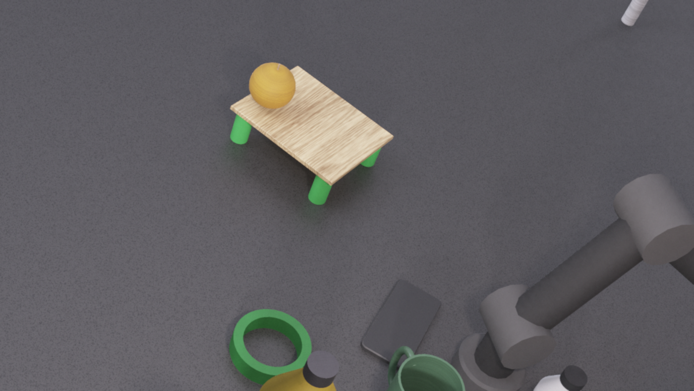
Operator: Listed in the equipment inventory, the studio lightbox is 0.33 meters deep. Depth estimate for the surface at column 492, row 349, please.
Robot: Its depth is about 1.34 meters.
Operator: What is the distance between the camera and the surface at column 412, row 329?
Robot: 1.42 meters.
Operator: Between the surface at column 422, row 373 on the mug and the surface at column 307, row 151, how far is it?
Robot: I get 0.4 meters.
